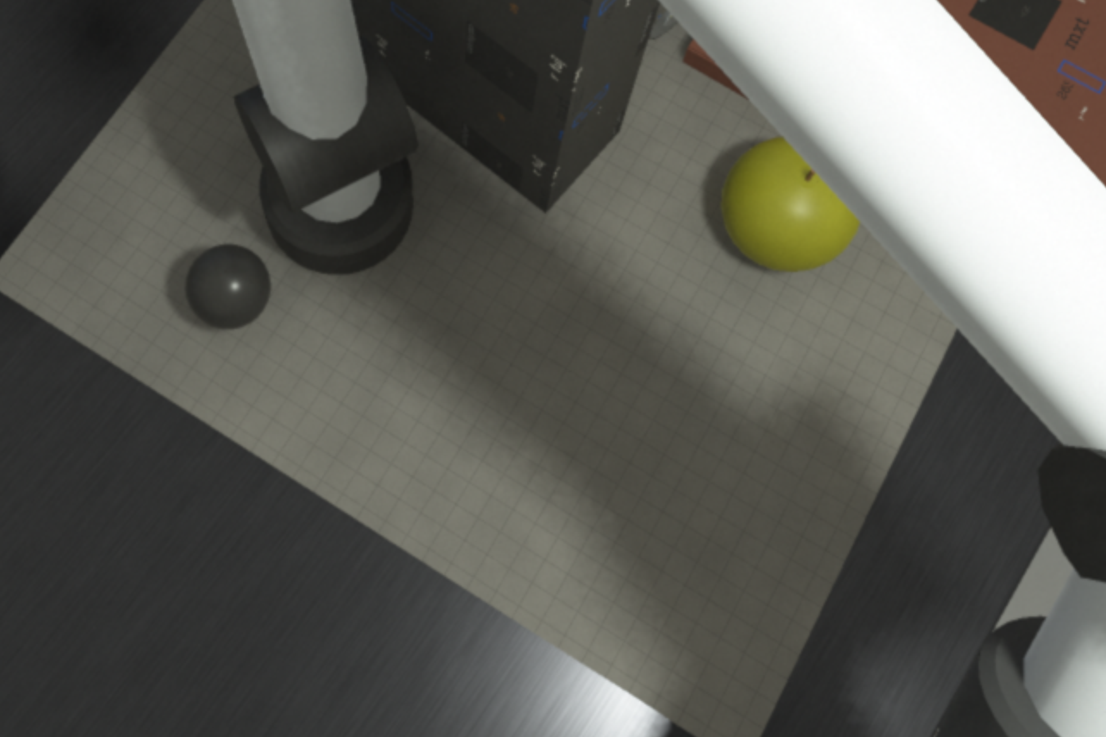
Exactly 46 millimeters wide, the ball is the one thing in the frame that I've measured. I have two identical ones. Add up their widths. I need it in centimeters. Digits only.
9.2
